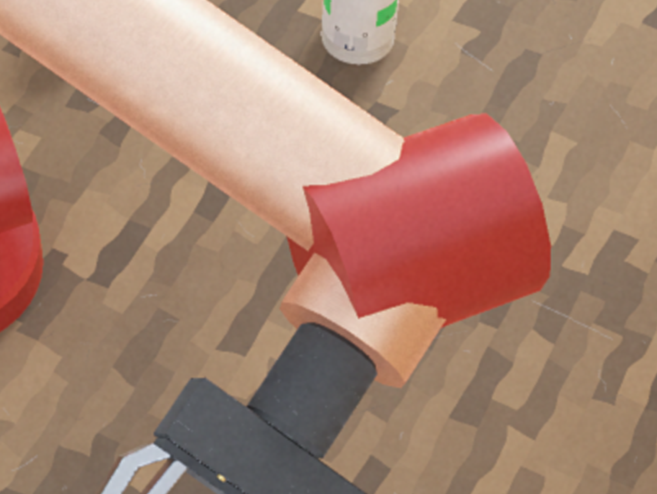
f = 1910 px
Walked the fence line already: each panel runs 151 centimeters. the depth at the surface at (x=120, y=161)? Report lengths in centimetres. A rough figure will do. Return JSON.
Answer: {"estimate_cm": 134}
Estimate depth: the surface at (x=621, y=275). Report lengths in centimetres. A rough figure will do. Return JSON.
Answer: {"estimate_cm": 131}
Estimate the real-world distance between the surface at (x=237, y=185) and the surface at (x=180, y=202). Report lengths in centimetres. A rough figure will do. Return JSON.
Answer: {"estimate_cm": 35}
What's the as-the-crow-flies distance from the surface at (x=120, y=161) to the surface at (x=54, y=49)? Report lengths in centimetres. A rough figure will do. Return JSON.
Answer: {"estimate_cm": 37}
